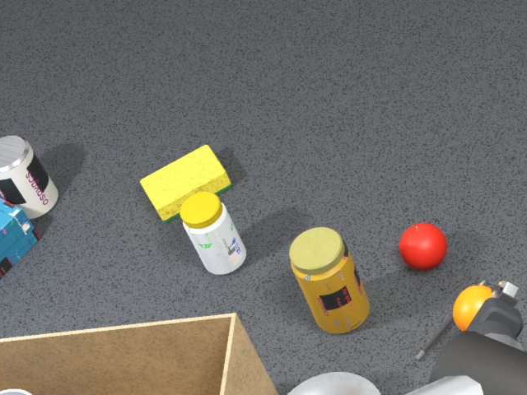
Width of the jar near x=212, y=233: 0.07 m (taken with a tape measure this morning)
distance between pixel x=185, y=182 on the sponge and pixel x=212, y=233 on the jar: 0.21 m
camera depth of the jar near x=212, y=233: 2.21 m
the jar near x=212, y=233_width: 0.07 m
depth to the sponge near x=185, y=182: 2.38 m
